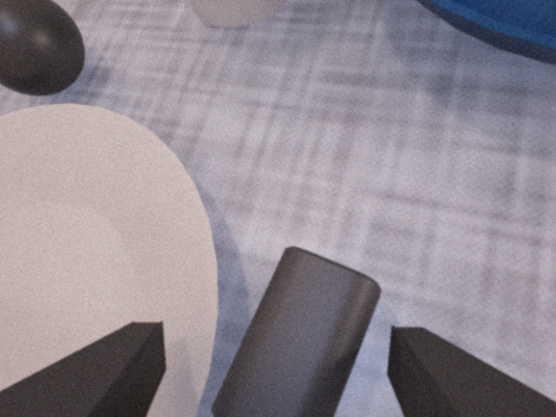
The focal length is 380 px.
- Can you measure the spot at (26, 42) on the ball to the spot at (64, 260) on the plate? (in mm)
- 86 millimeters
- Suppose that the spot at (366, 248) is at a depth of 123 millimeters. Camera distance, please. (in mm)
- 123 millimeters
